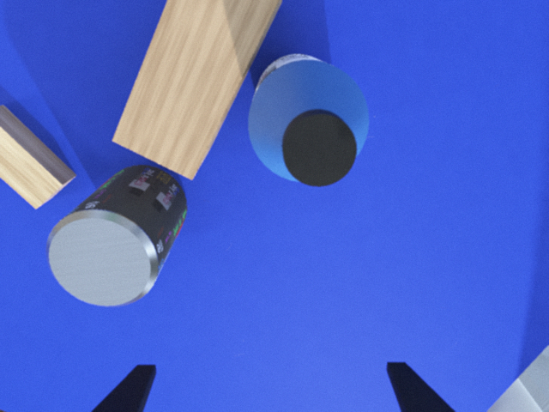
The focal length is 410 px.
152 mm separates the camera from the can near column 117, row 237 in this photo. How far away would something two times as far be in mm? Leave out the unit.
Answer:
304
